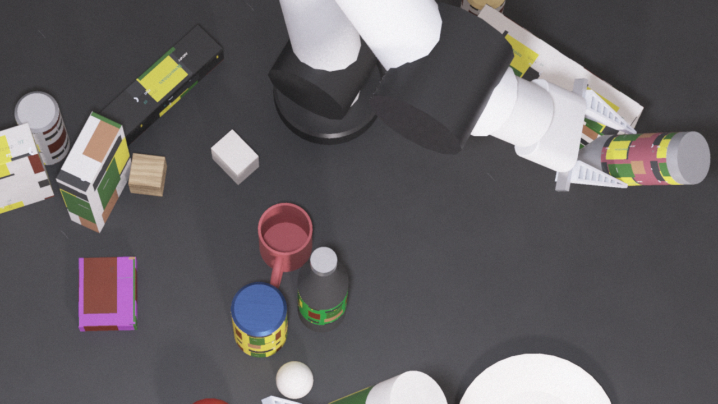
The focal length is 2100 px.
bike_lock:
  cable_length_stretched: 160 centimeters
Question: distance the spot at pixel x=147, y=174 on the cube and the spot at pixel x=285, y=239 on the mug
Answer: 19 centimeters

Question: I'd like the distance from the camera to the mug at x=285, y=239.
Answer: 262 centimeters

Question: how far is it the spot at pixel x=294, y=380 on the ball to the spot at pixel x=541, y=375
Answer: 30 centimeters

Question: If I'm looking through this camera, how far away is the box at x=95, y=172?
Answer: 246 centimeters

